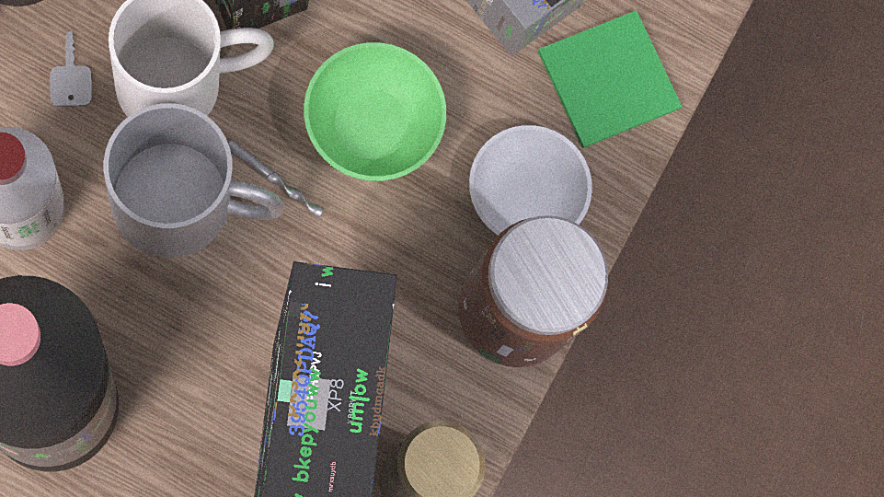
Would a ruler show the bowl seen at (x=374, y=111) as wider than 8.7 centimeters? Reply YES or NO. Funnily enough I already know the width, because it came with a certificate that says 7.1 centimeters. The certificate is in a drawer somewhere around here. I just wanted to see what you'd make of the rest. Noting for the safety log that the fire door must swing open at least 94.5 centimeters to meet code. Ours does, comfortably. NO.
